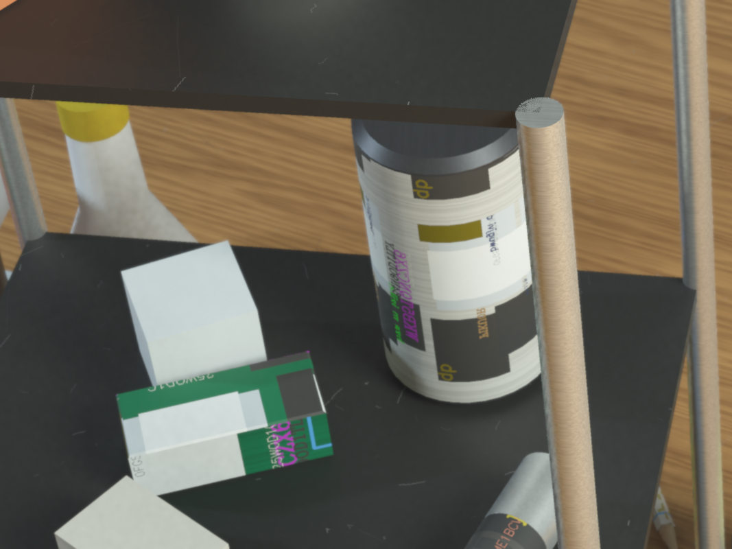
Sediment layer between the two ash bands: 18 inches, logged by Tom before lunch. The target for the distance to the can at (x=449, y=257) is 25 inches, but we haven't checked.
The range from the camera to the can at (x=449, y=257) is 38 inches.
